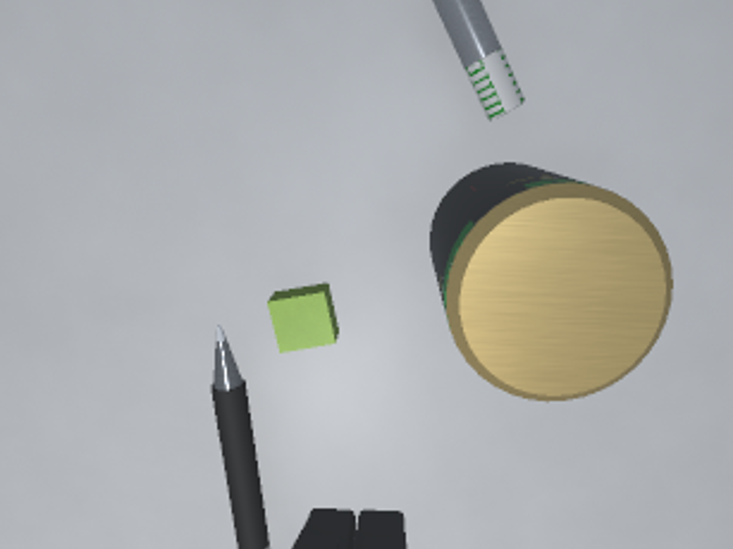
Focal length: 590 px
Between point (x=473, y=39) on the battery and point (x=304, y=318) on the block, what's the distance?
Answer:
5.8 inches
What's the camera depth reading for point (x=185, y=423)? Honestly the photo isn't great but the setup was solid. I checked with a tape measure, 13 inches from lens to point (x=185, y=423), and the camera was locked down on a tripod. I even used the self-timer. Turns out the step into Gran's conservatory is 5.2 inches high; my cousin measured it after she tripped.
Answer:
13 inches
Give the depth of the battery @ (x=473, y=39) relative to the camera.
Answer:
10.2 inches
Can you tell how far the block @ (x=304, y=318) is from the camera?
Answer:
11.5 inches
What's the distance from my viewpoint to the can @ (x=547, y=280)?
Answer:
7.3 inches
